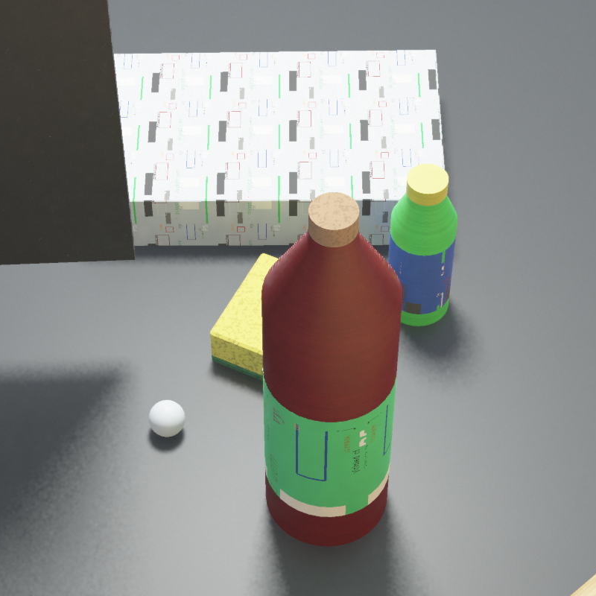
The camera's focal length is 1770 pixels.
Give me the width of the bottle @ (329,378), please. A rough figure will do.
about 9 centimetres
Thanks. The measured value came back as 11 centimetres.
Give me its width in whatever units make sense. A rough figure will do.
11 centimetres
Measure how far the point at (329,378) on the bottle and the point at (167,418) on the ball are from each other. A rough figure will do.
about 30 centimetres
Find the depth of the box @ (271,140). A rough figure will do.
about 186 centimetres
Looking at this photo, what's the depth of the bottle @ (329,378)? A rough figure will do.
about 143 centimetres
